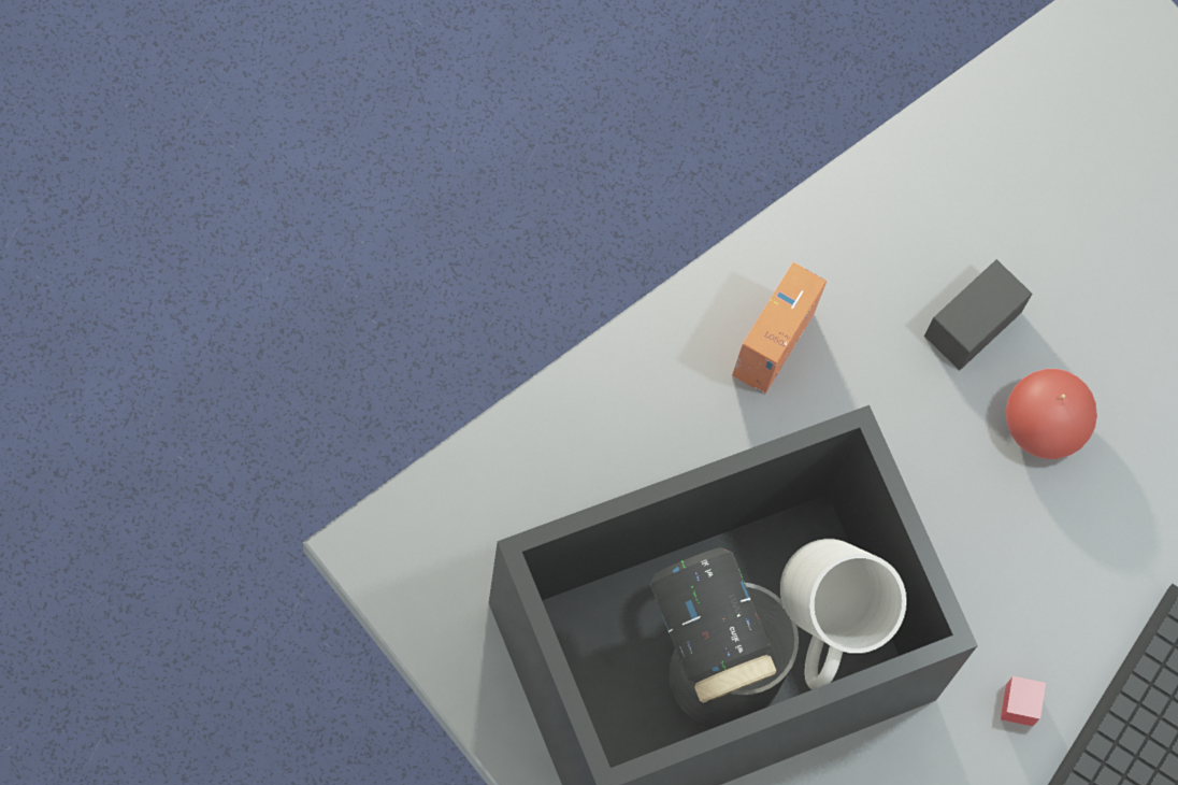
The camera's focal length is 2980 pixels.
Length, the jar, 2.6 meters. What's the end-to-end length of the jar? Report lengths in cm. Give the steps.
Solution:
2.6 meters can't be right, so I'll go by the picture.
Depth ≈ 215.4 cm
Opposite edges: (687, 560), (739, 688)
Apparent size = √((739 − 687)² + (688 − 560)²) = 138 px
True size = depth × apparent size / focal length = 215.4 × 138 / 2980 = 10.0 cm
